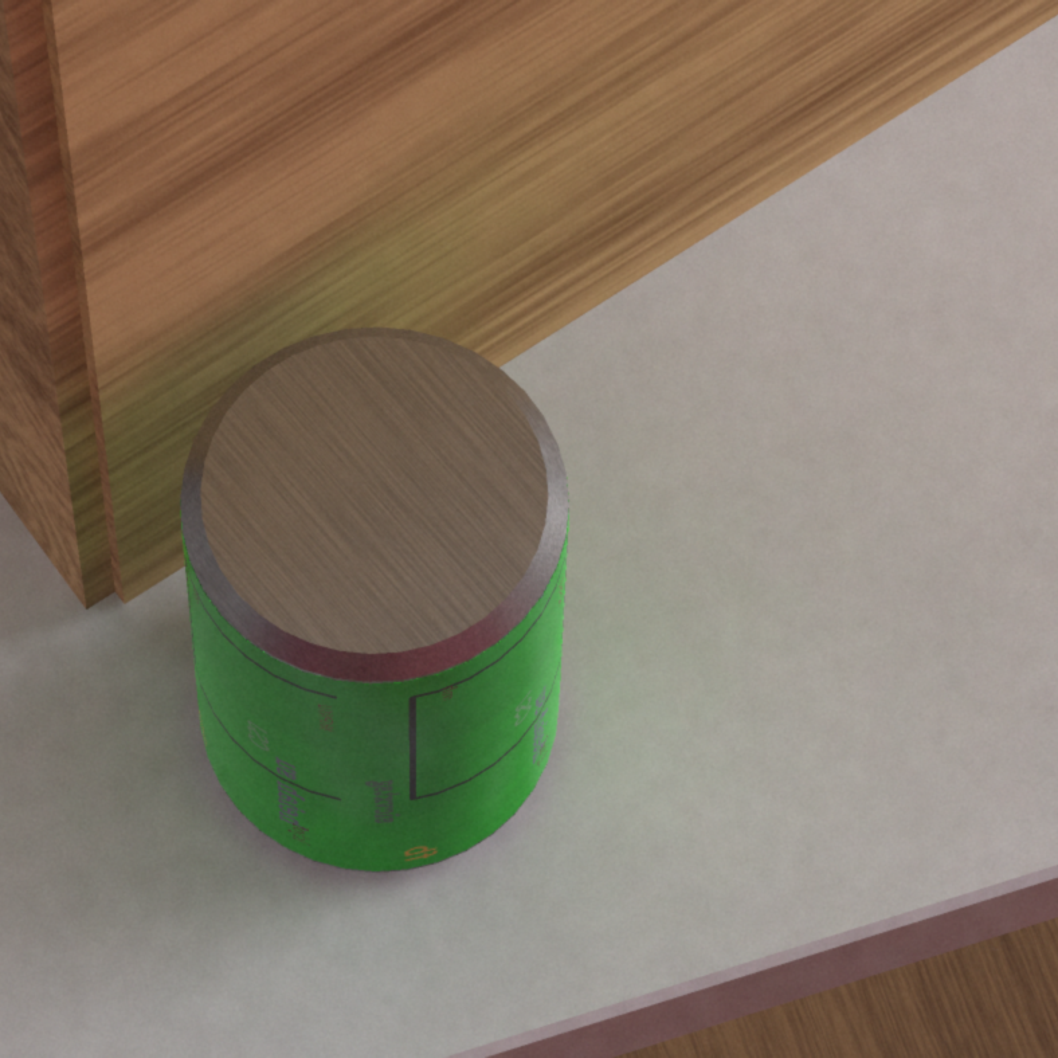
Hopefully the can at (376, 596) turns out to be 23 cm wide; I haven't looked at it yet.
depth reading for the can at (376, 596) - 110 cm
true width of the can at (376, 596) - 7 cm
